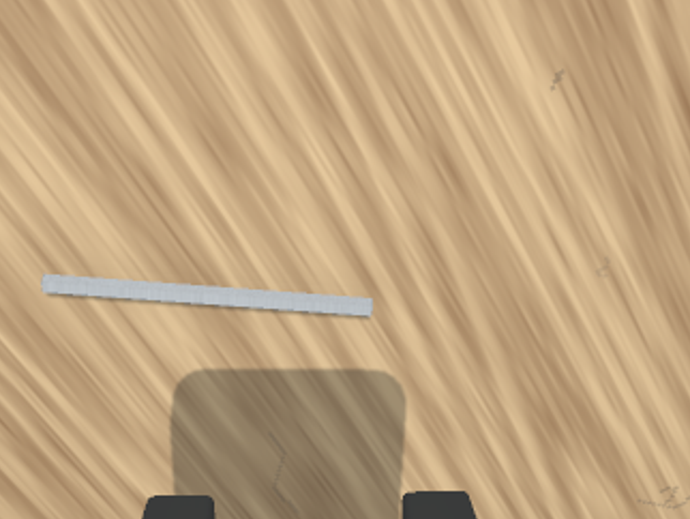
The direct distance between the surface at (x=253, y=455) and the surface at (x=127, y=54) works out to 7.8 cm.
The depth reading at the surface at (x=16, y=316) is 16.1 cm.
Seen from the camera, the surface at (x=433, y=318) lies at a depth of 16.6 cm.
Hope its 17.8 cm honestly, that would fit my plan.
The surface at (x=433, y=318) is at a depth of 16.6 cm.
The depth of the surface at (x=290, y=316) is 16.4 cm.
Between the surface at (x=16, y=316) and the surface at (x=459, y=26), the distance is 8.9 cm.
